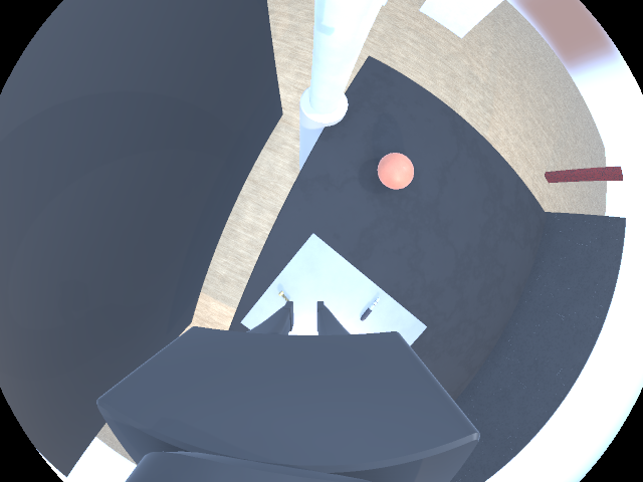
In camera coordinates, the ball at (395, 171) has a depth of 13 in.
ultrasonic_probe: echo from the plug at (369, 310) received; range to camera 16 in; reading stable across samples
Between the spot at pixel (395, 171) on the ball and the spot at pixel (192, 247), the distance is 27 in.
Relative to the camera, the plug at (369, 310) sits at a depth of 16 in.
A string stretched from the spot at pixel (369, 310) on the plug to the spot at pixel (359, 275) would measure 3 in.
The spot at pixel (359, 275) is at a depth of 16 in.
